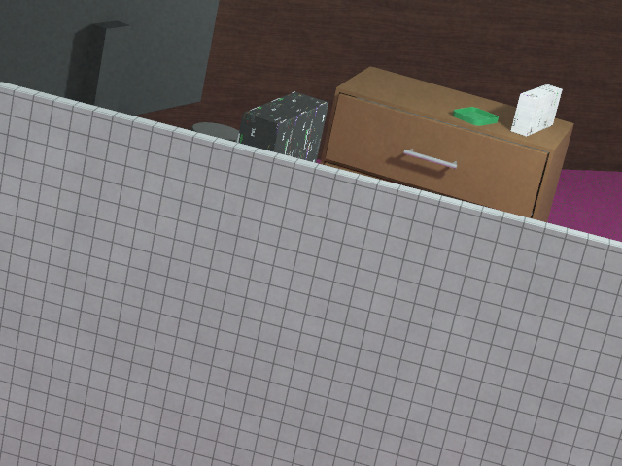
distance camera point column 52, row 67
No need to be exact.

2.1 m

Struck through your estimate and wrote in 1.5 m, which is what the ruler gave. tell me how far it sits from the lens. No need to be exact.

1.5 m

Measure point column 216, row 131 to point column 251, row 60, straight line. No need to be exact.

2.3 m

